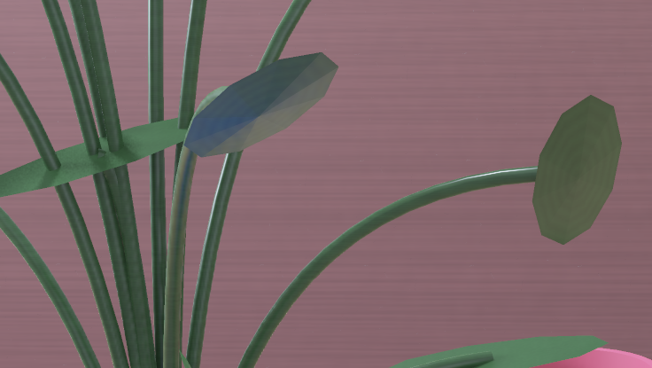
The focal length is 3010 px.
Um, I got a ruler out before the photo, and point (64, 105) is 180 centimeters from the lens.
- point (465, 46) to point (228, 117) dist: 105 centimeters
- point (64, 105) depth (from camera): 180 centimeters
